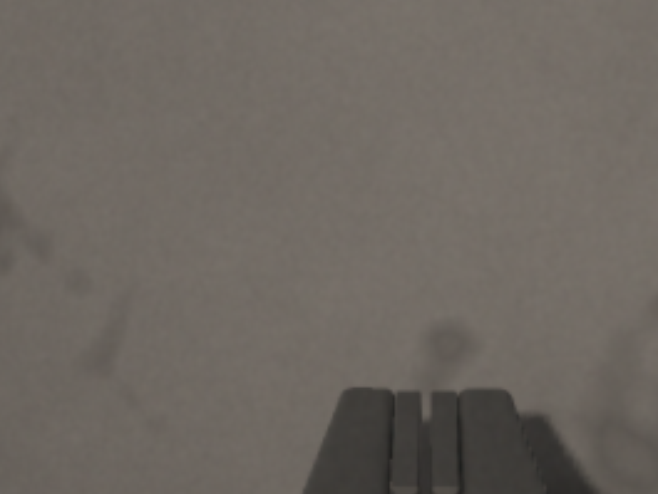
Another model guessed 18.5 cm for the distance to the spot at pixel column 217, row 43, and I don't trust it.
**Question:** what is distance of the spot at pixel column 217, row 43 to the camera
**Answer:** ~13.5 cm

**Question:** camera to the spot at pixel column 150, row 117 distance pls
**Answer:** ~13.7 cm

